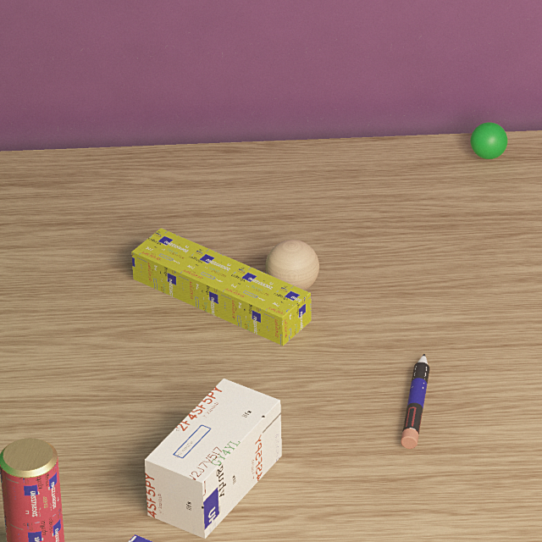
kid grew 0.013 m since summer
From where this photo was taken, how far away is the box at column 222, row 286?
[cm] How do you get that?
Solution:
Physical size ≈ 19.7 cm
Edges: (136, 249), (307, 324)
Apparent size = √((307 − 136)² + (324 − 249)²) = 187 px
Focal length ≈ 3240 px
Distance = focal length × physical size / apparent size = 3240 × 19.7 / 187 = 341.3 cm
